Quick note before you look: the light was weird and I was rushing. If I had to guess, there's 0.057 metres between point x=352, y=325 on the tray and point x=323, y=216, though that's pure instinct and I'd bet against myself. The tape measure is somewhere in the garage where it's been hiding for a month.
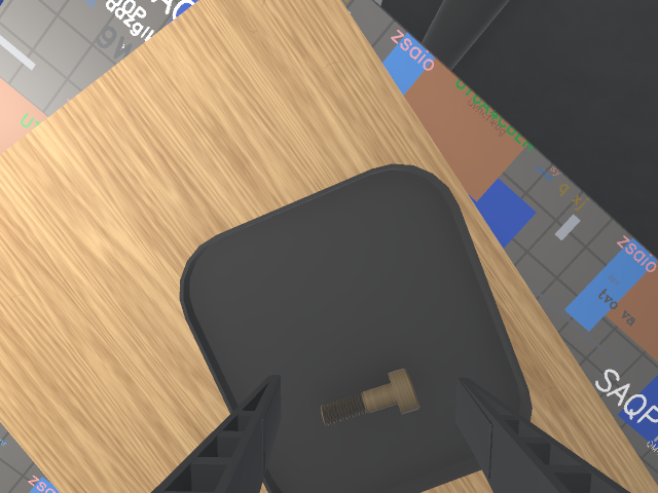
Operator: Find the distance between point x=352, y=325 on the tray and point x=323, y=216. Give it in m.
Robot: about 0.068 metres
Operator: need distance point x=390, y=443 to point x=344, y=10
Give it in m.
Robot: about 0.259 metres
